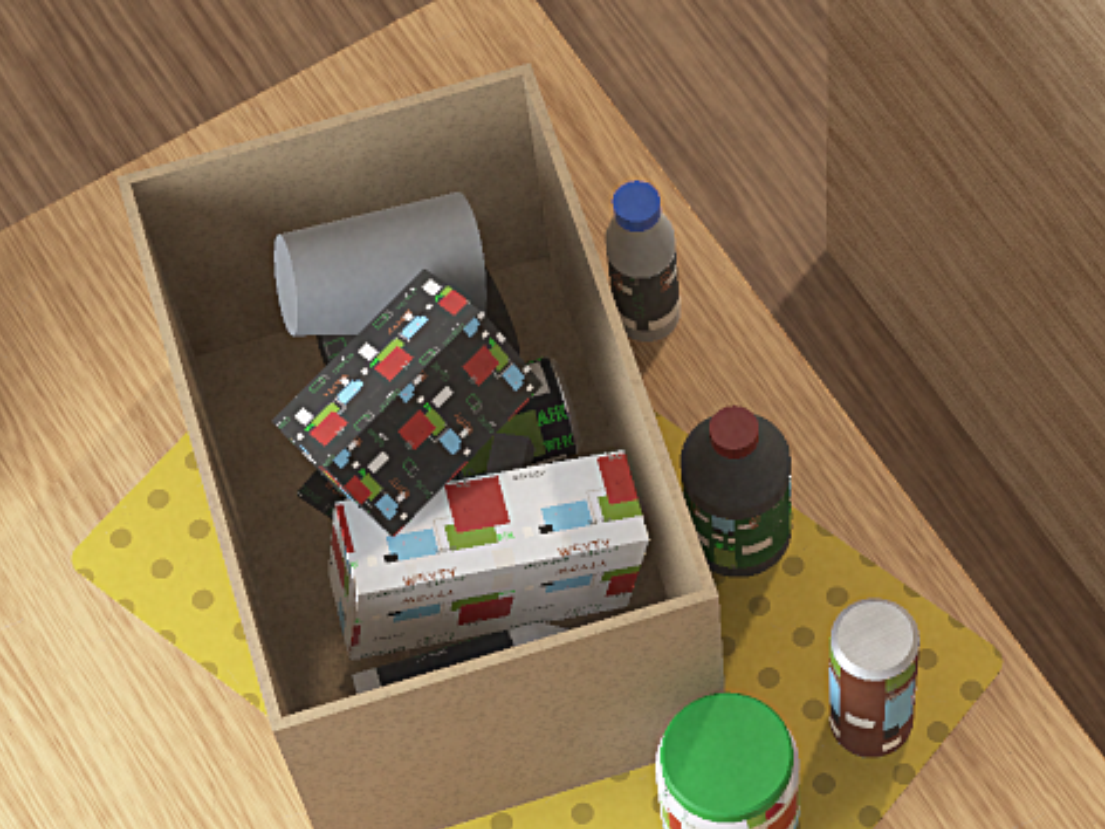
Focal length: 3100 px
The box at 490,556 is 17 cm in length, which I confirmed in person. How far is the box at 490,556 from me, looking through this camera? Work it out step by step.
Physical size ~ 17.0 cm, as given
Edge pixels: (330, 583), (645, 522)
Size in pixels = sqrt((645 - 330)**2 + (583 - 522)**2) = 321 px
Depth = focal length * physical size / size in pixels = 3100 * 17.0 / 321 = 164.2 cm
